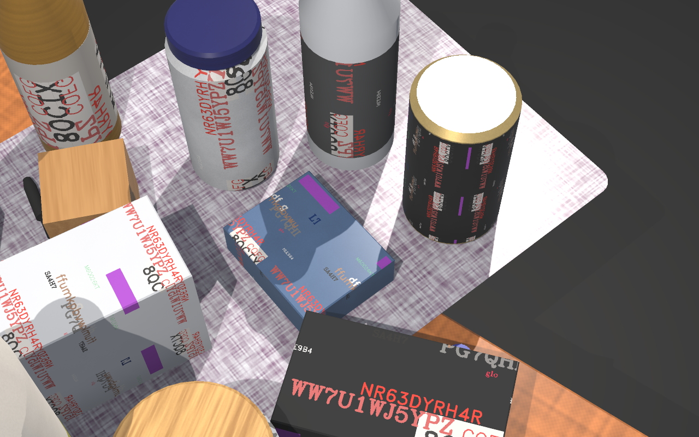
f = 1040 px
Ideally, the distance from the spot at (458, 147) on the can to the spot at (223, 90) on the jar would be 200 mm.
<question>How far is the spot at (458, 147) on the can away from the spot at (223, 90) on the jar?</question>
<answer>144 mm</answer>
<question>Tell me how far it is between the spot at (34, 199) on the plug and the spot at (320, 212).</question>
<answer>198 mm</answer>
